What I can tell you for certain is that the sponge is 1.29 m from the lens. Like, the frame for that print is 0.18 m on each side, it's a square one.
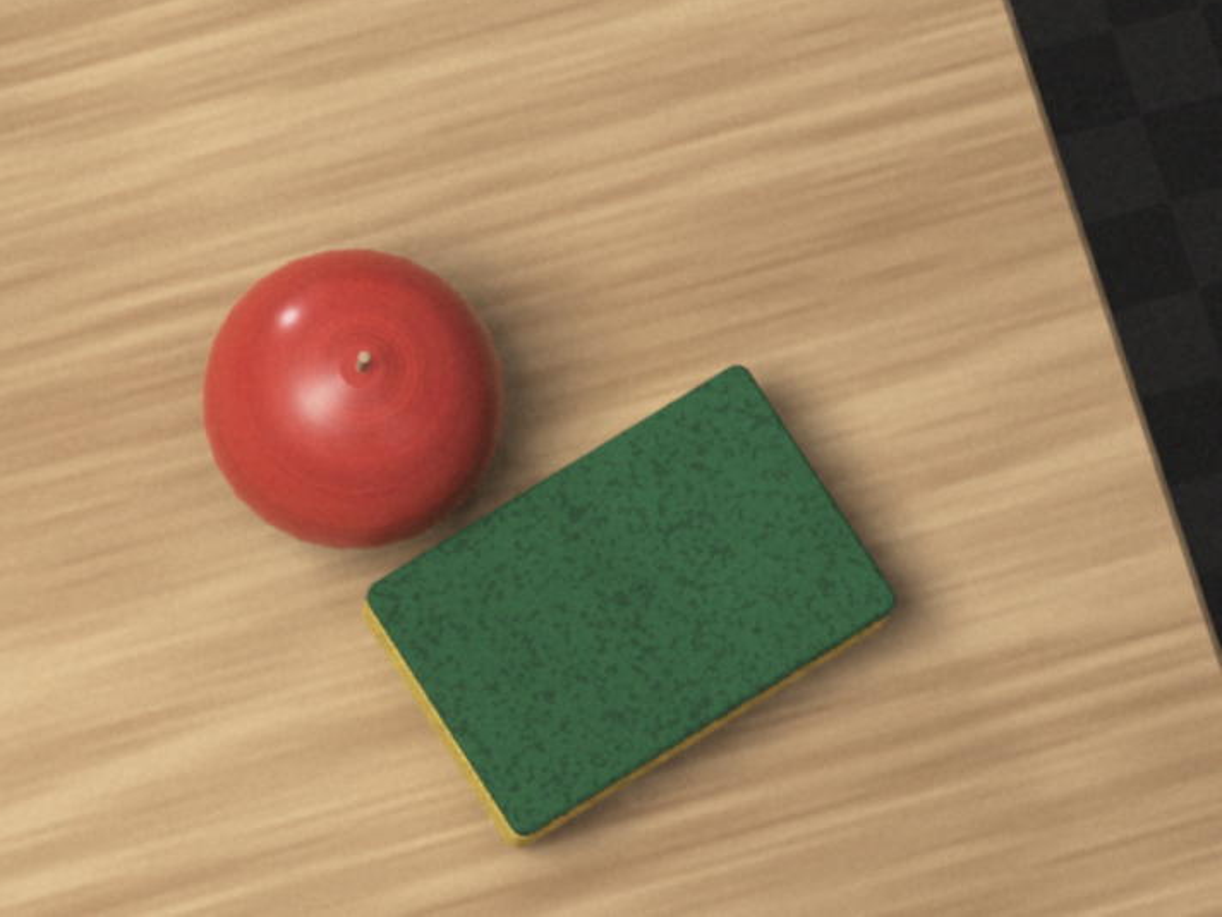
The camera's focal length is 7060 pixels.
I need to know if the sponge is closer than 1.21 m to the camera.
No.

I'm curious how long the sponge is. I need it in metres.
The overall length of the sponge works out to 0.09 m.

